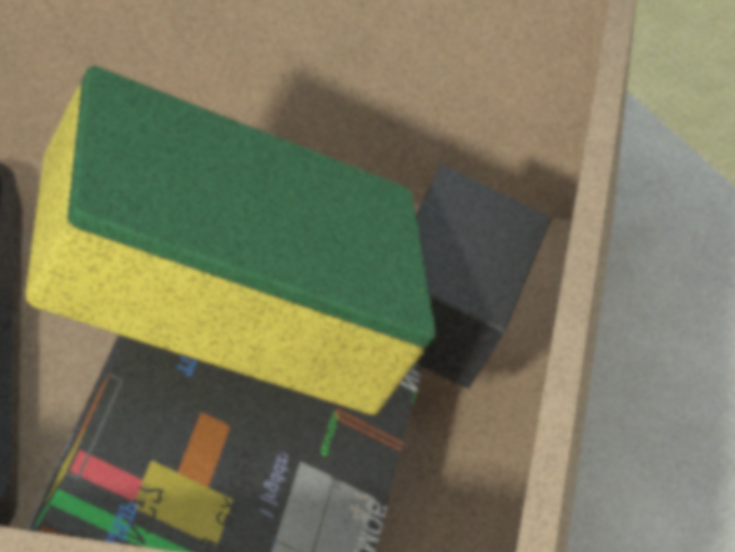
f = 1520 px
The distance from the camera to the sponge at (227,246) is 42.5 centimetres.
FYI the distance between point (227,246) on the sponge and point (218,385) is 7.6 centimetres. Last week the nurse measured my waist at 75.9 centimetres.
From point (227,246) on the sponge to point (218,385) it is 7.6 centimetres.
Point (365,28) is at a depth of 60.1 centimetres.
